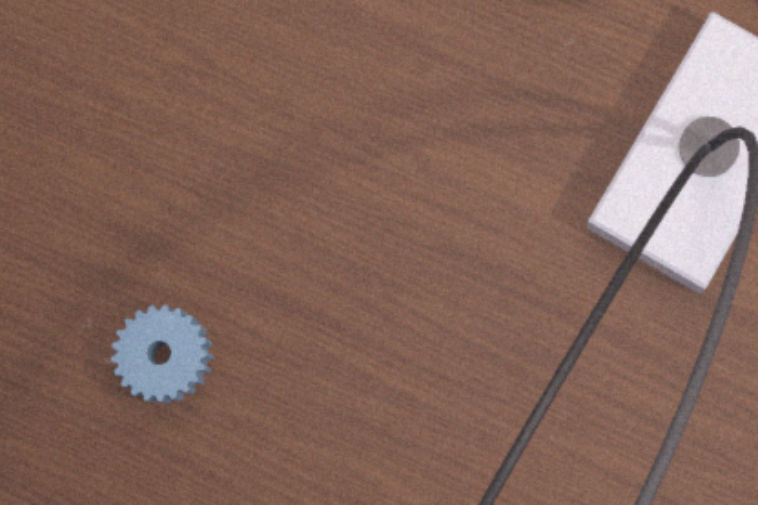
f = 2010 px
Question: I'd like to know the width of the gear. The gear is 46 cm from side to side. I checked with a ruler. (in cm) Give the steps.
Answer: 46 cm can't be right, so I'll go by the picture.
Distance: about 98.7 cm
Edges: (112, 360), (206, 348)
Size in pixels = sqrt((206 - 112)^2 + (360 - 348)^2) = 95 px
Physical size = distance * size in pixels / focal length = 98.7 * 95 / 2010 = 4.7 cm
